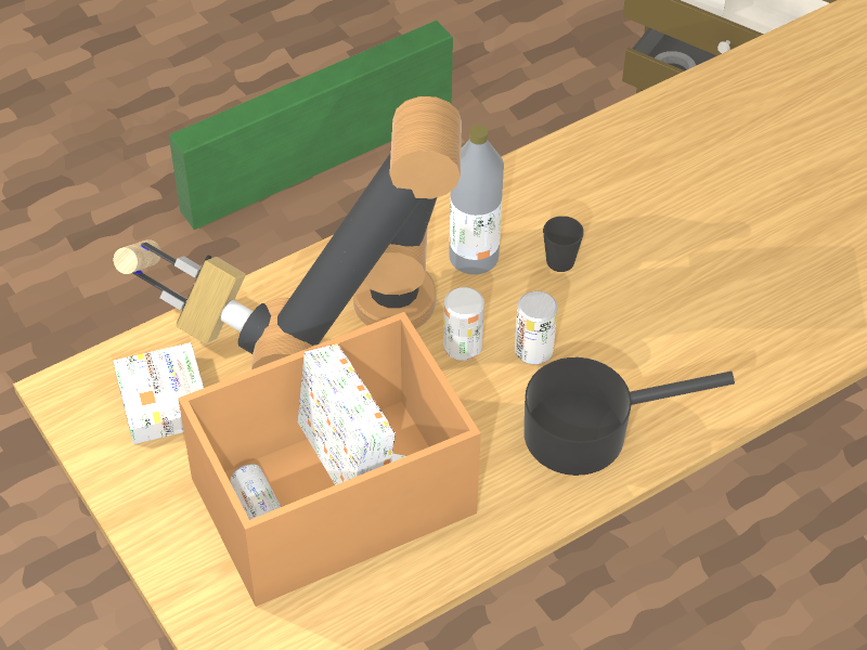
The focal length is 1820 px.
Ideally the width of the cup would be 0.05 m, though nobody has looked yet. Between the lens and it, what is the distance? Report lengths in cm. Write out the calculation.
Real size ~ 6.1 cm
Opposite edges: (544, 243), (580, 243)
Size in pixels = 580 - 544 = 36 px
Depth = focal length * real size / size in pixels = 1820 * 6.1 / 36 = 308.4 cm
